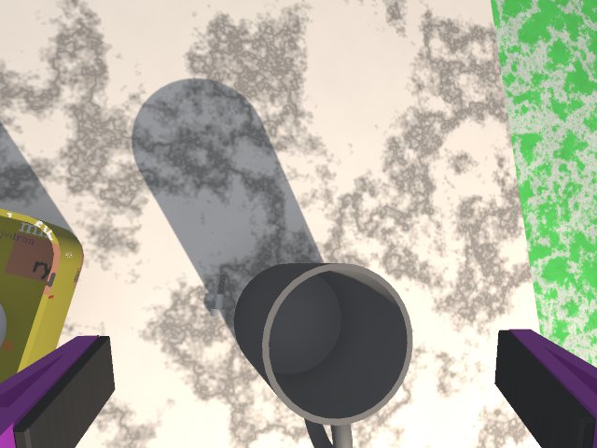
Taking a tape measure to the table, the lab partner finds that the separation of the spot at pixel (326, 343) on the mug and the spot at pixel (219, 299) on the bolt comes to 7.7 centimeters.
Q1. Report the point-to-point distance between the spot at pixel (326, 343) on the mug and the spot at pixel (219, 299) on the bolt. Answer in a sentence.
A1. It comes to 7.7 centimeters.

